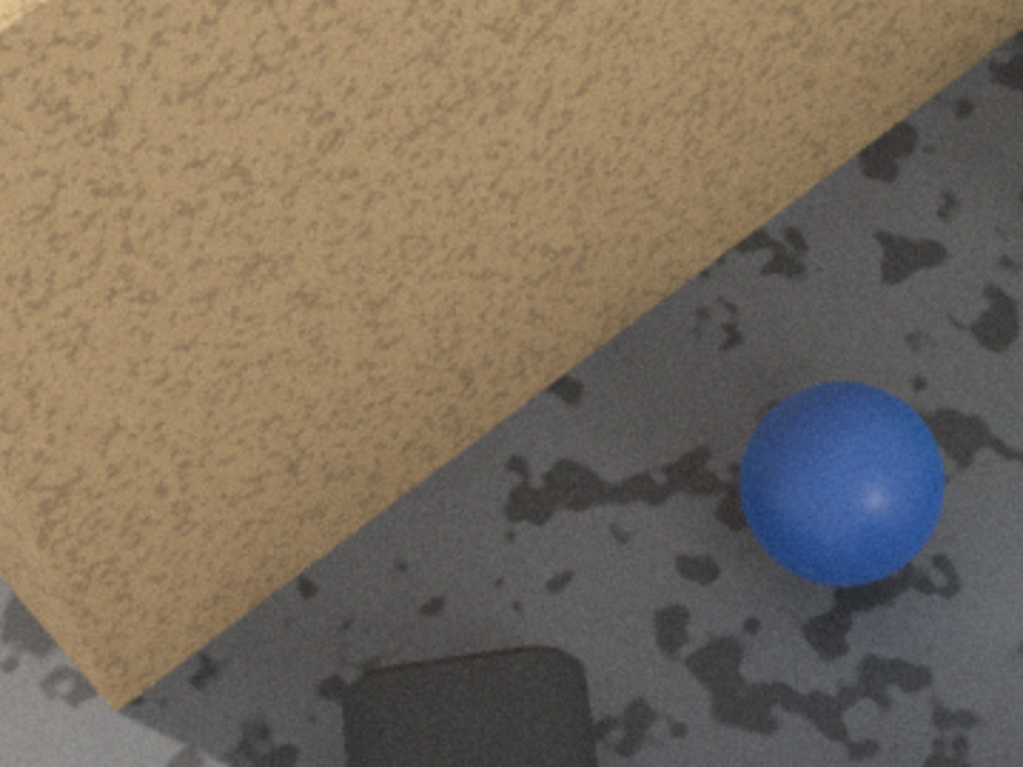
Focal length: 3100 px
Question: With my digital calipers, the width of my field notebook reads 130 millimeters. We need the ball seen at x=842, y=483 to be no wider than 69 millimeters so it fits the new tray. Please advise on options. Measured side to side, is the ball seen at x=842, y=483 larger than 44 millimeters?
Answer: No.

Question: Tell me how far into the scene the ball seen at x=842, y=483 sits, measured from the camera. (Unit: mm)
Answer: 490 millimeters, roughly.

